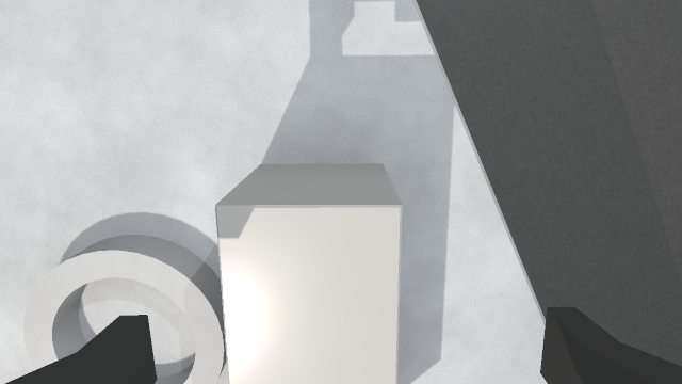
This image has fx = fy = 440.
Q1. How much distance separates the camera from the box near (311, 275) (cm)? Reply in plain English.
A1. I'd estimate 15.7 centimetres.

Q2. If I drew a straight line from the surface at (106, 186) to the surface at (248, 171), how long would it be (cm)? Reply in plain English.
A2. I get 7.8 centimetres.

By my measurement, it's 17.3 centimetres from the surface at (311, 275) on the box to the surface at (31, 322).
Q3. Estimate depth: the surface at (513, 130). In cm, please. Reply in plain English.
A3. Depth: 94.3 centimetres.

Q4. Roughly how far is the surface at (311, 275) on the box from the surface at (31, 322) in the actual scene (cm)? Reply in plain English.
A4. It comes to 17.3 centimetres.

